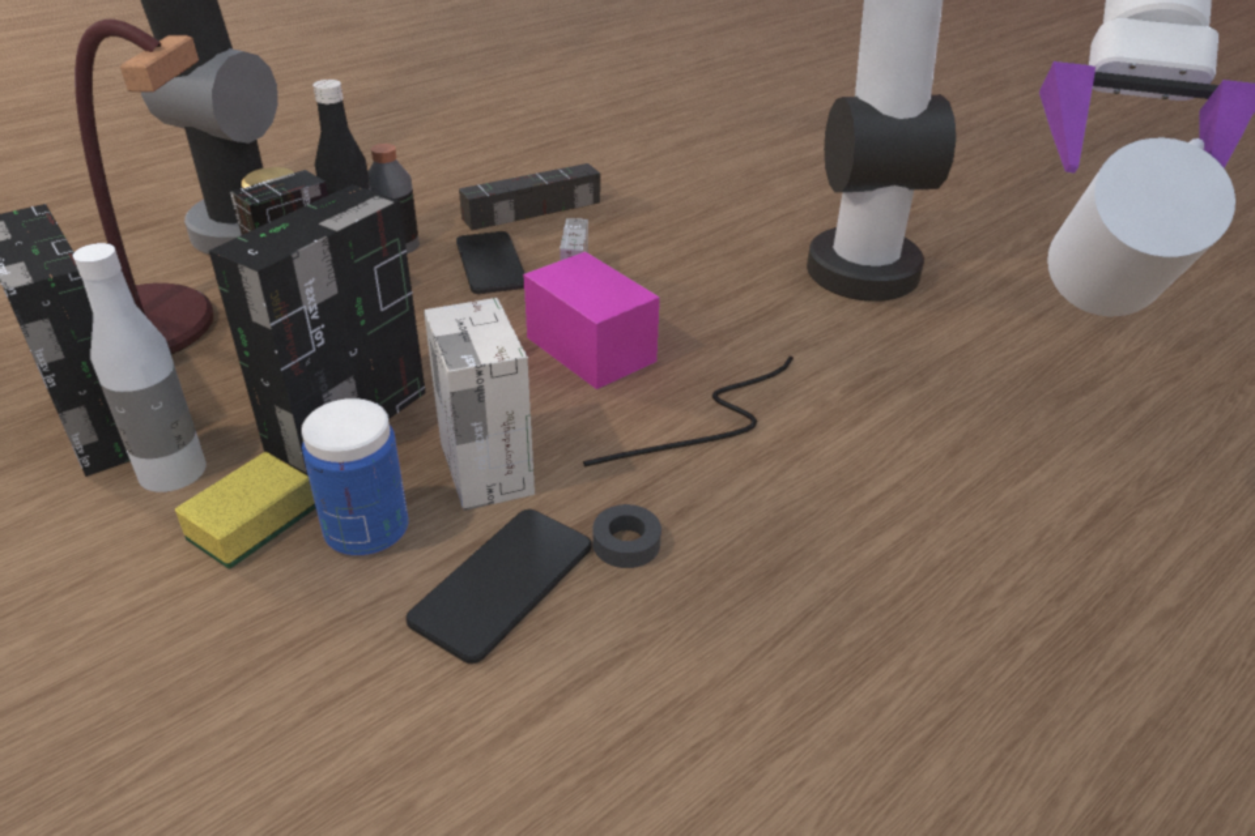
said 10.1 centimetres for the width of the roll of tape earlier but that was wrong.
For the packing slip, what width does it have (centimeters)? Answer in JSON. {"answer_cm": 5.8}
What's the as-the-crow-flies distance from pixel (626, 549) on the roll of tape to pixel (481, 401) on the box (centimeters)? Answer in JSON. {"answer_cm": 17.5}
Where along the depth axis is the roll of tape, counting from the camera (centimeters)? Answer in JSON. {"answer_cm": 81.4}
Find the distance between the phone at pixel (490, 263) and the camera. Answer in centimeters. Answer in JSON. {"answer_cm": 122.3}
